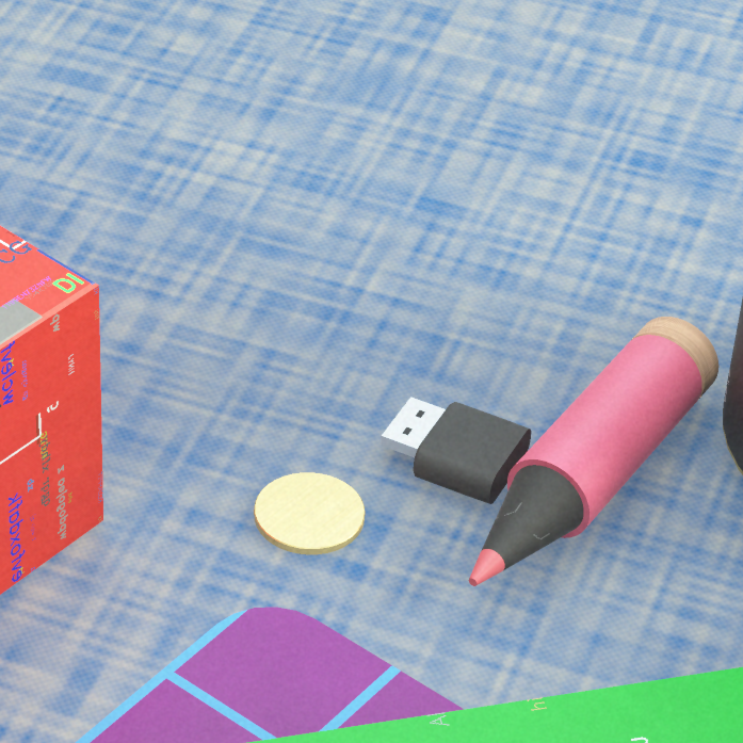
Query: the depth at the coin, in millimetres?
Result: ~557mm
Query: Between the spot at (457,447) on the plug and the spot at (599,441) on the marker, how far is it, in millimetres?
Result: ~30mm
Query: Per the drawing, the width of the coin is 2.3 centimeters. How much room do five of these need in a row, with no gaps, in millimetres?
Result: 115mm
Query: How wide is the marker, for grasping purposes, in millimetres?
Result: ~19mm
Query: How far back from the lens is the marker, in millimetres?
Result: ~568mm
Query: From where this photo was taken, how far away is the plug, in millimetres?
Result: ~581mm
